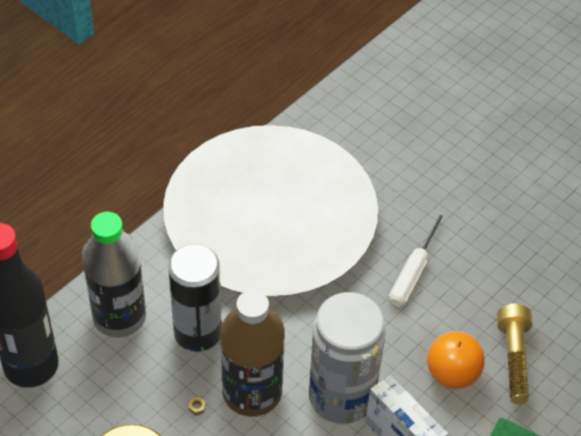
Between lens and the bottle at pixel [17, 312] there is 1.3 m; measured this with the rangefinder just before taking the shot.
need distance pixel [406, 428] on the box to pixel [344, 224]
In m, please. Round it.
0.3 m.
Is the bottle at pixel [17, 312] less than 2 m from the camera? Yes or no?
Yes.
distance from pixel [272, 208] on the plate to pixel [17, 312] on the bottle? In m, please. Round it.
0.4 m.
